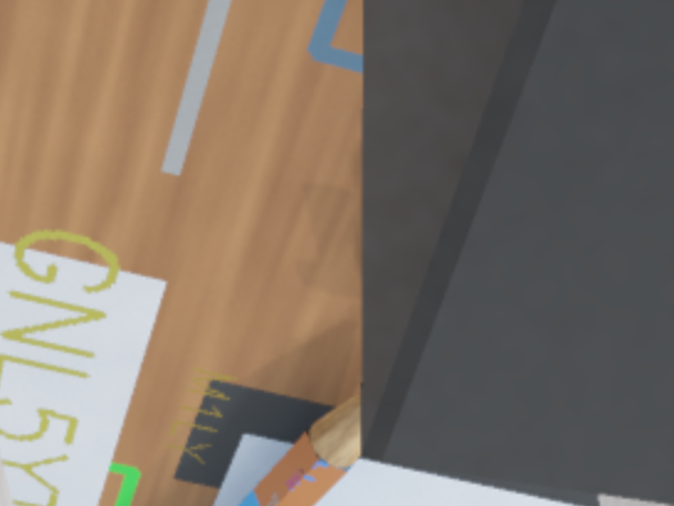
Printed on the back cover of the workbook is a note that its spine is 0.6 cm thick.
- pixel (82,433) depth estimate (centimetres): 20.8
